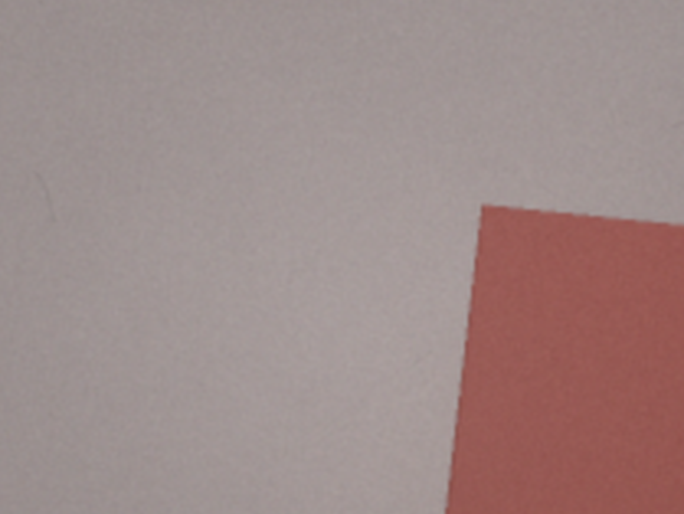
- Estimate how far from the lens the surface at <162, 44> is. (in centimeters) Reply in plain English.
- About 20.1 centimeters from the camera.
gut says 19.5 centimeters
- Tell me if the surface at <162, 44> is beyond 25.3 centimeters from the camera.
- No.
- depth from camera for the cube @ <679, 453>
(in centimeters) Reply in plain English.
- 11.1 centimeters or so.
